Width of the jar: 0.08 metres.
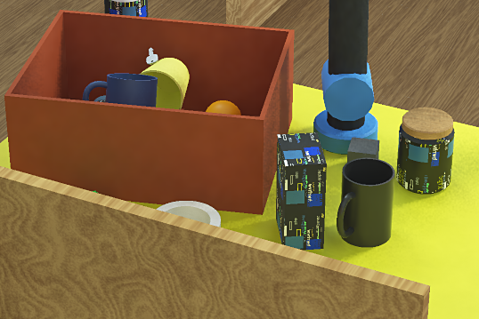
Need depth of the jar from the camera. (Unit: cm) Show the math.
Real span = 8.0 cm (given)
Edge pixels: (398, 148), (452, 152)
Span in pixels = √((452 − 398)² + (152 − 148)²) = 54 px
Focal length ≈ 1530 px
Distance = focal length × real span / span in pixels = 1530 × 8.0 / 54 = 226.7 cm
